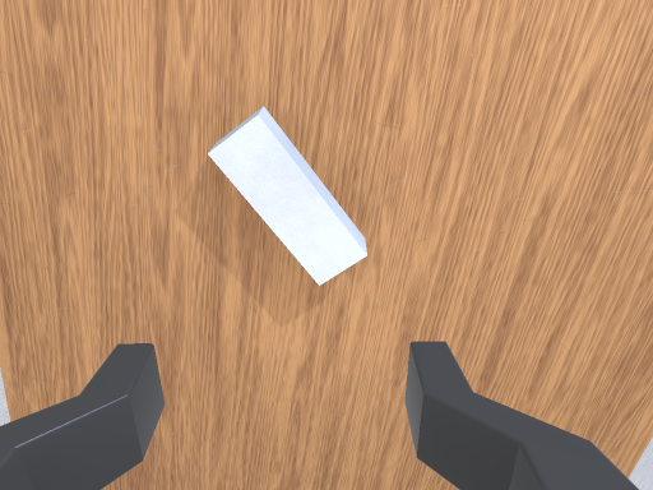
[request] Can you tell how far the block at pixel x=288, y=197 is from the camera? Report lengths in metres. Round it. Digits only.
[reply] 0.23
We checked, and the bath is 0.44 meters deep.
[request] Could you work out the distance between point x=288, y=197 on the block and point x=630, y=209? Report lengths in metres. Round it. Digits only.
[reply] 0.17
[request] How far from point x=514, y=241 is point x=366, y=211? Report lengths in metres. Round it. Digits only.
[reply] 0.08
